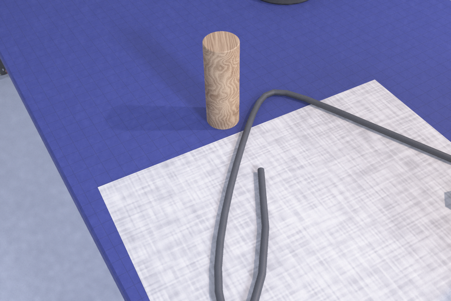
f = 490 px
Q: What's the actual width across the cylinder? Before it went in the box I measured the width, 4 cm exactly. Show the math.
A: Physical size = 4.0 cm (your figure)
No estimate is needed, so the answer is 4.0 cm.
